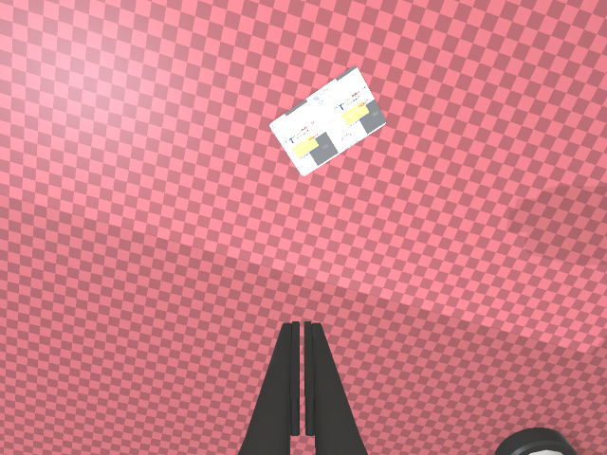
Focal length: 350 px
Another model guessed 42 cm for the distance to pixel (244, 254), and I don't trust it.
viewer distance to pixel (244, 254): 34 cm
